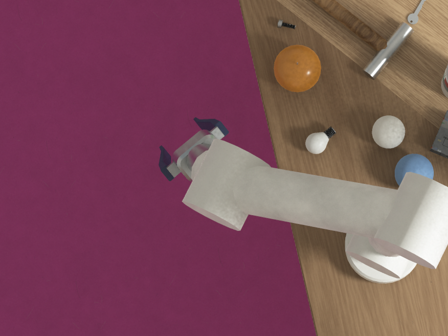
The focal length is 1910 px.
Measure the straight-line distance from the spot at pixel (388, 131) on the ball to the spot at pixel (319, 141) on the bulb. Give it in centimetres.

12cm

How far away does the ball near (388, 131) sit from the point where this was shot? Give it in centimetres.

324cm

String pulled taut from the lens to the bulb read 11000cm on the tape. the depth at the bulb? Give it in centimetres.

That 11000cm doesn't fit this picture. I'd estimate 326cm.

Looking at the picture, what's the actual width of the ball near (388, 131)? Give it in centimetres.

5cm

